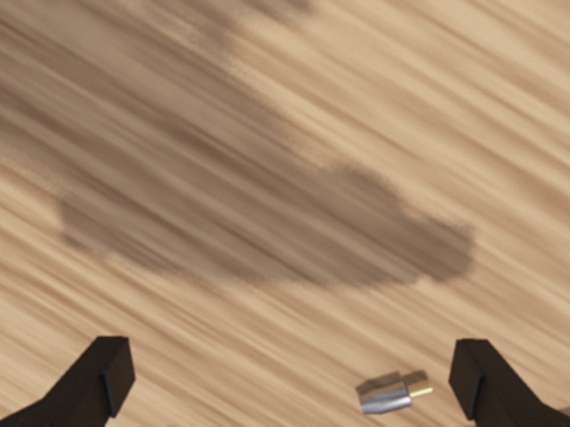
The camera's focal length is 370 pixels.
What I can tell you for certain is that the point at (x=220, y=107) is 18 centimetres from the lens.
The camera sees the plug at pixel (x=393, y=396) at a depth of 18 centimetres.
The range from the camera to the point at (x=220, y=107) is 18 centimetres.
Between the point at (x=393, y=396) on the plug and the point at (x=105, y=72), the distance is 22 centimetres.
